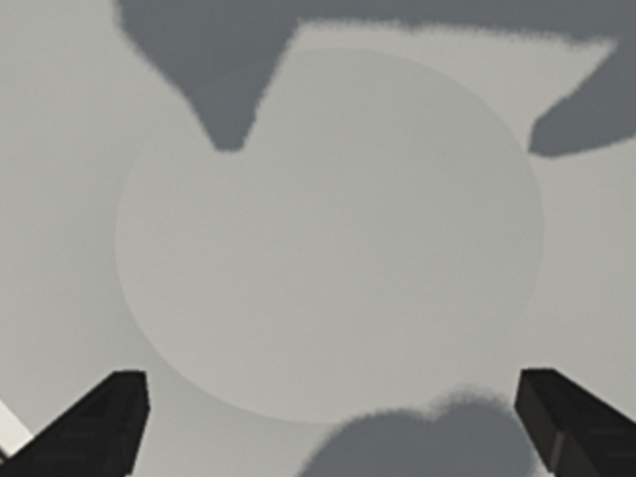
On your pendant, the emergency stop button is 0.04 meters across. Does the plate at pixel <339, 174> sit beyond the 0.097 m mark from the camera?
yes
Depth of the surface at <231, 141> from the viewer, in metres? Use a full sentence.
Measured from the camera, the surface at <231, 141> is 0.148 m away.
